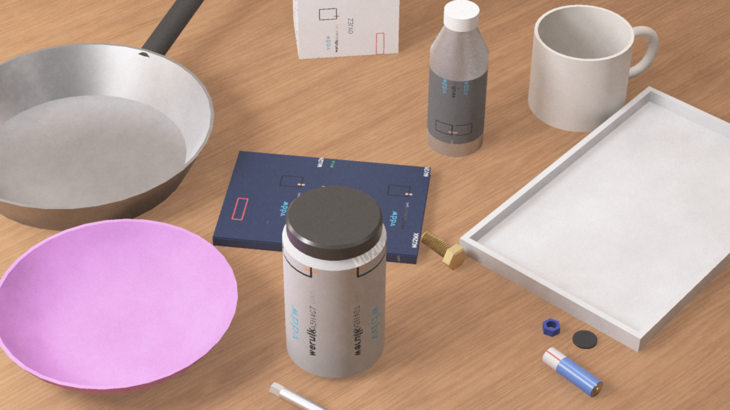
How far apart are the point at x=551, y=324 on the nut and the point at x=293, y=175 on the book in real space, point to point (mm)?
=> 276 millimeters
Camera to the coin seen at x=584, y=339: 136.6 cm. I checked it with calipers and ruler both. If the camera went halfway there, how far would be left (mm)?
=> 683 millimeters
